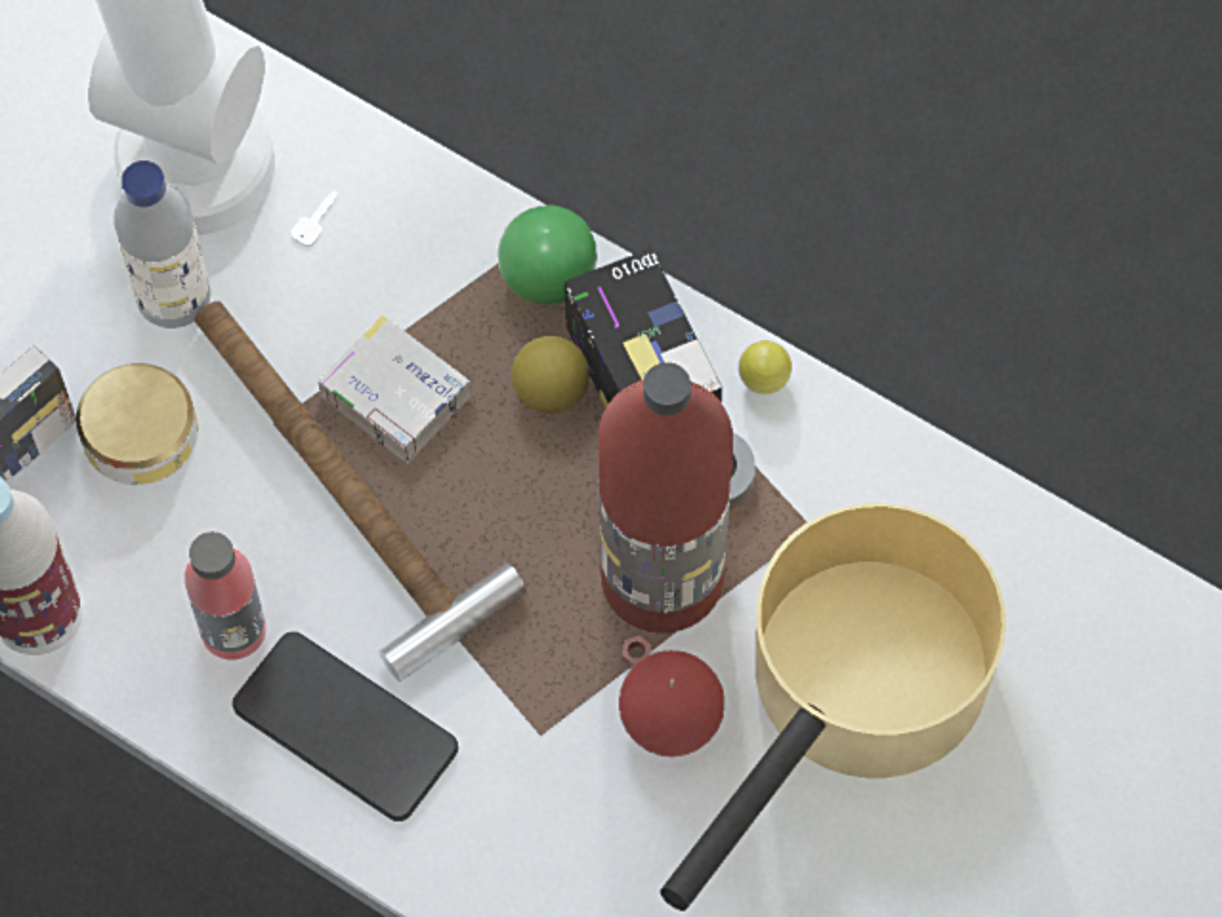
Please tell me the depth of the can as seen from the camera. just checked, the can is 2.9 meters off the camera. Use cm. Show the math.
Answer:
Distance from the camera ≈ 290.0 cm (your figure)
Answer: 290.0 cm
